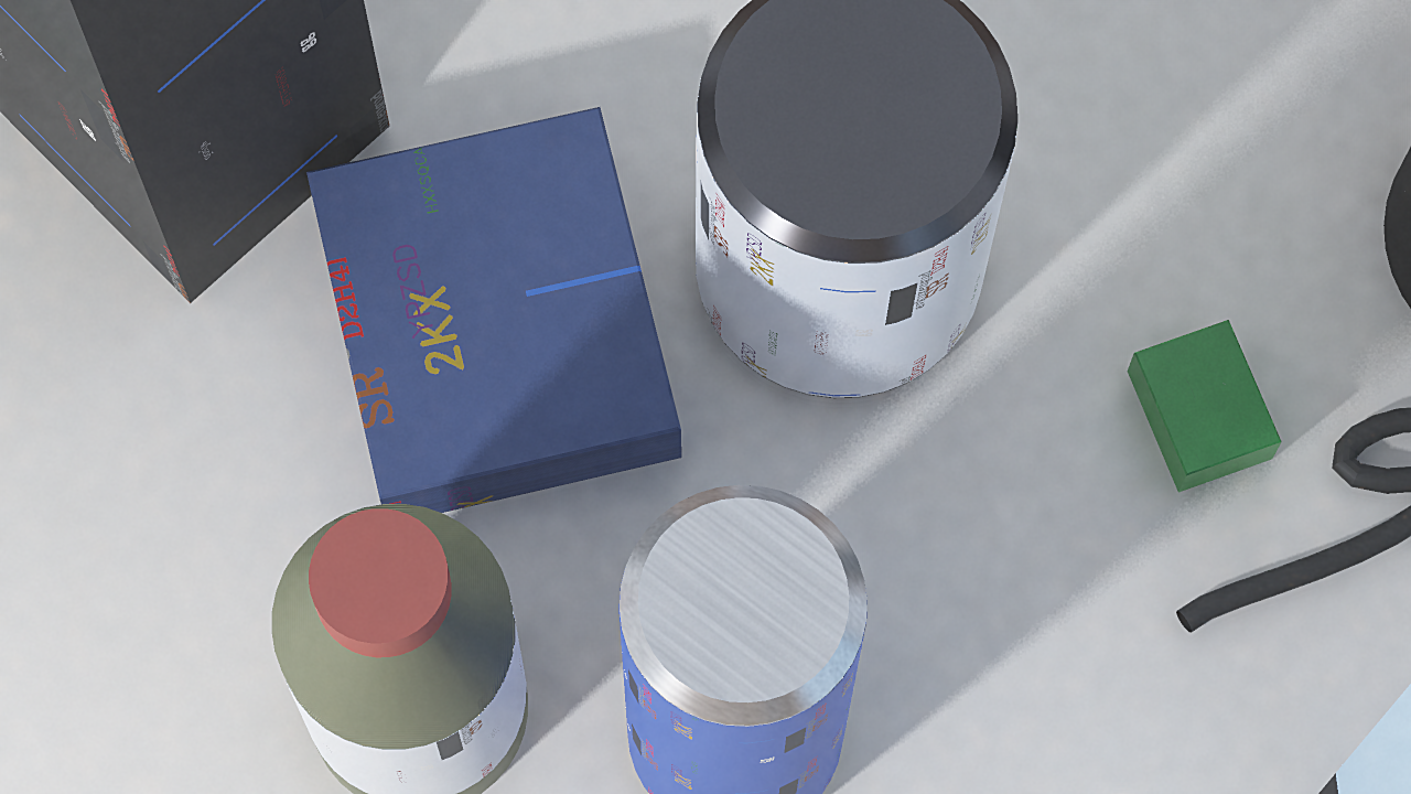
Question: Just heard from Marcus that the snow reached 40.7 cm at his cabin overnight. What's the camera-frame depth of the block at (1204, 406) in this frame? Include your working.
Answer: Real size ≈ 2.8 cm
Edge pixels: (1151, 428), (1255, 383)
Size in the image = √((1255 − 1151)² + (428 − 383)²) = 113 px
Focal length ≈ 3610 px
Depth = focal length × real size ÷ size in the image = 3610 × 2.8 ÷ 113 = 89.5 cm
